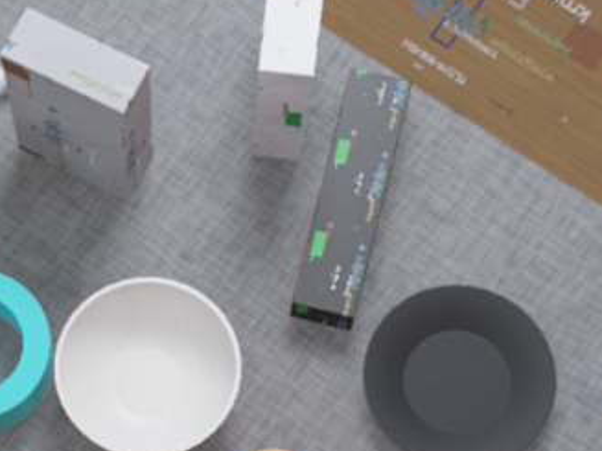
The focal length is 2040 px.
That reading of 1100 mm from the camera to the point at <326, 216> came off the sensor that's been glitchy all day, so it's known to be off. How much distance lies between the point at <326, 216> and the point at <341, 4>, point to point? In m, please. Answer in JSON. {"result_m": 0.8}
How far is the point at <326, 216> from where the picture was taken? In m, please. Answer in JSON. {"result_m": 1.53}
